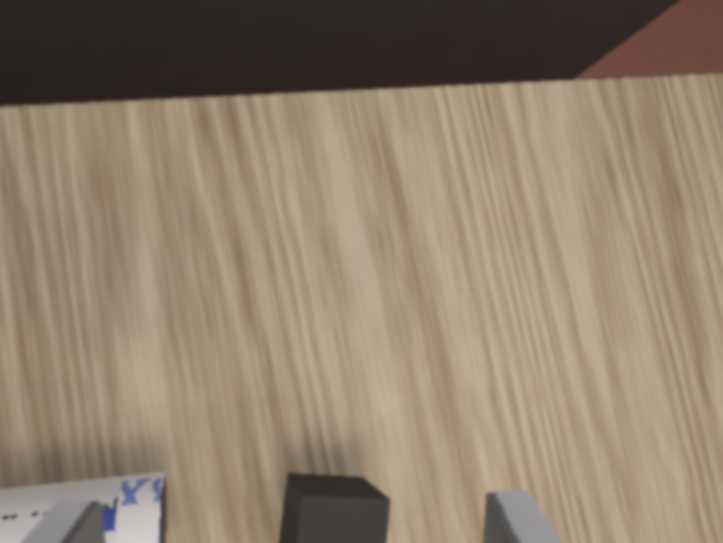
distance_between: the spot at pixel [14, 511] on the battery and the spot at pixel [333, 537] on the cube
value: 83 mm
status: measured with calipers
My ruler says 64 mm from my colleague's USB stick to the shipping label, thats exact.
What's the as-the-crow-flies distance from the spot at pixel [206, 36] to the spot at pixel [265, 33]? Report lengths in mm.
approx. 48 mm
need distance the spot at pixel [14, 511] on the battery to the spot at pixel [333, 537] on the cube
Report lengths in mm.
83 mm
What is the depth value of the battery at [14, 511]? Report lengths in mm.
approx. 117 mm
